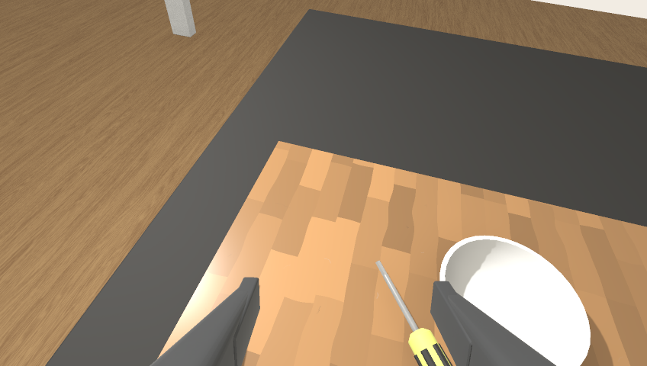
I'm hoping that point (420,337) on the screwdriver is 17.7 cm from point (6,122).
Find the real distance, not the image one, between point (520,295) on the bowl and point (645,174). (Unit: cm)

21.6

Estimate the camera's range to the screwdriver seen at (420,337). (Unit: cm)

17.1

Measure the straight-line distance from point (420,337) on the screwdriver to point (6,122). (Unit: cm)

226

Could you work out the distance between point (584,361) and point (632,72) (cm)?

46.4

